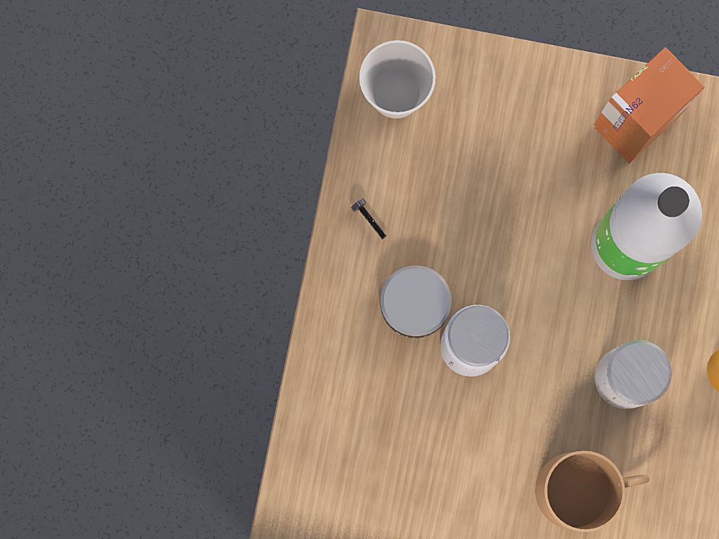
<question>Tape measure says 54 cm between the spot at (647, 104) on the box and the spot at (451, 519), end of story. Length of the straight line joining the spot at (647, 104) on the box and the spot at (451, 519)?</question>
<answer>54 cm</answer>
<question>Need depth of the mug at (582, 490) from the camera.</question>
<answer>About 196 cm</answer>
